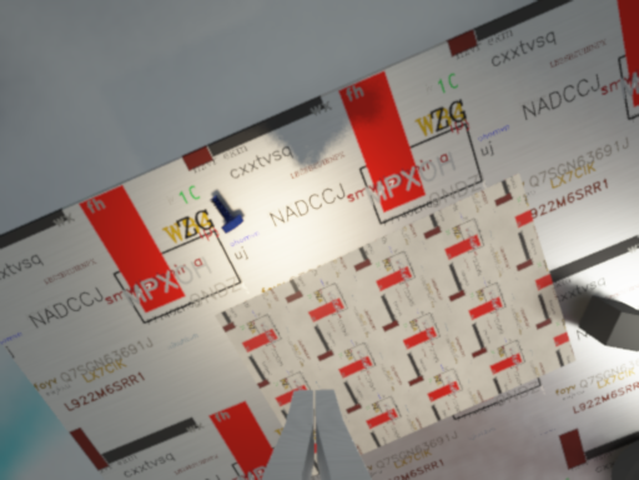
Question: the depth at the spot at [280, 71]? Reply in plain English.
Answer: About 105 cm from the camera.

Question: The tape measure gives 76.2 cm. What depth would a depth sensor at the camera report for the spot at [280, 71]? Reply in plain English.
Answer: 76.2 cm.

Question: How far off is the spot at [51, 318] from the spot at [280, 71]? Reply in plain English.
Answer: Straight line: 63.7 cm.

